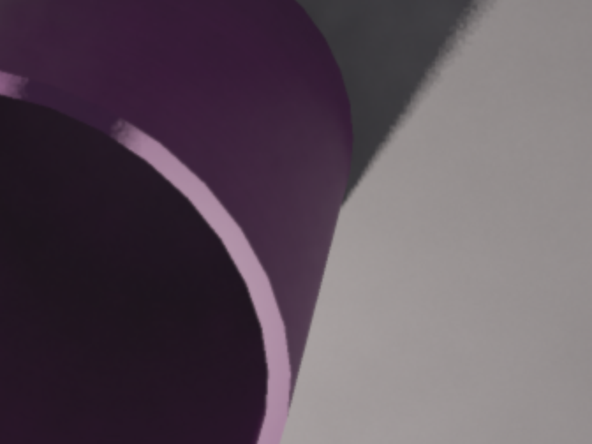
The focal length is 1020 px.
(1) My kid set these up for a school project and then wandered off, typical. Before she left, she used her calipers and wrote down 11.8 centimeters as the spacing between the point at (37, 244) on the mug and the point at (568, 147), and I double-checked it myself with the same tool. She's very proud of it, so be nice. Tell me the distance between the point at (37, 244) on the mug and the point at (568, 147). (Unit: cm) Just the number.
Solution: 11.8
